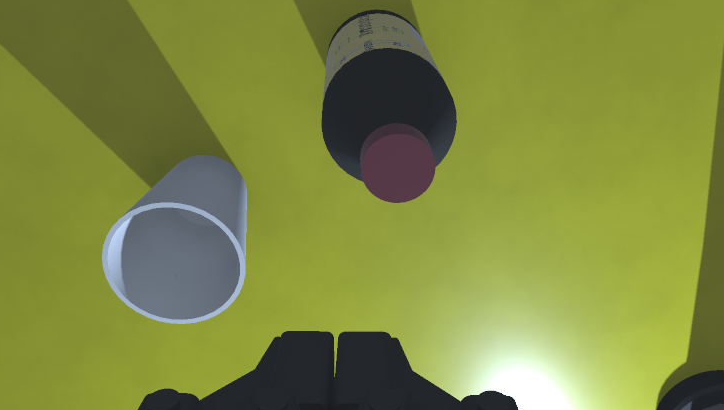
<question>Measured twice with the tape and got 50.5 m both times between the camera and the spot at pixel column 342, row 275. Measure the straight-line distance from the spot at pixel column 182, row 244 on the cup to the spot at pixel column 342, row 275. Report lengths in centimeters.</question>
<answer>Estimated: 12 cm.</answer>
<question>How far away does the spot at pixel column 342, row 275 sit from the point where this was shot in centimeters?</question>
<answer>That 50.5 m doesn't fit this picture. I'd estimate 50.5 cm.</answer>
